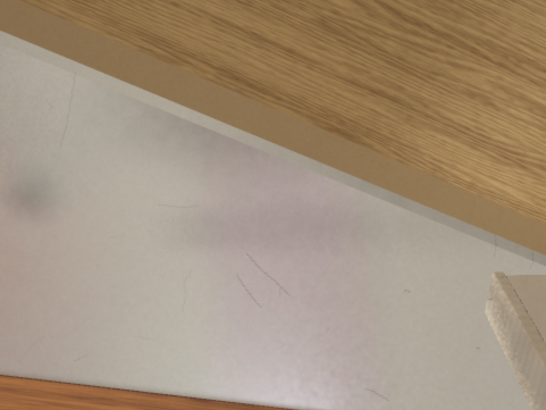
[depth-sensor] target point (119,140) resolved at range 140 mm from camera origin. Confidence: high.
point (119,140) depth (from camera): 140 mm.
